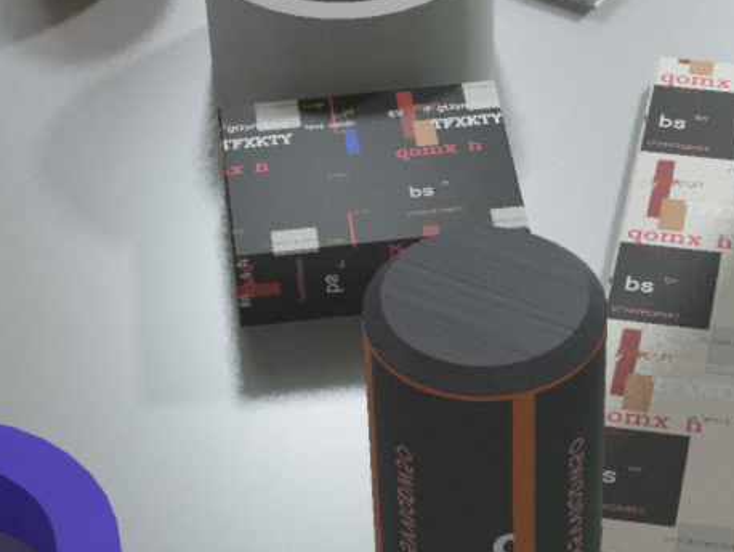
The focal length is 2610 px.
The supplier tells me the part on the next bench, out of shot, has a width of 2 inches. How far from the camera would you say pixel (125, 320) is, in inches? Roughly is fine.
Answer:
30
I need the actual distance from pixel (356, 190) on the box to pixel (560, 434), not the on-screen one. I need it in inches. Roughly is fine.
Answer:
8
